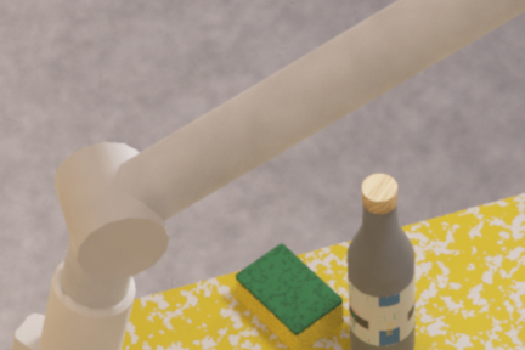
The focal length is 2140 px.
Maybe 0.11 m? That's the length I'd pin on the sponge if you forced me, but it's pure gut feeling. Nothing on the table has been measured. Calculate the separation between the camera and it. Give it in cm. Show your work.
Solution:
Real span ≈ 9.8 cm
Opposite edges: (252, 262), (327, 333)
Span in the image = √((327 − 252)² + (333 − 262)²) = 103 px
Depth = focal length × real span / span in the image = 2140 × 9.8 / 103 = 203.6 cm
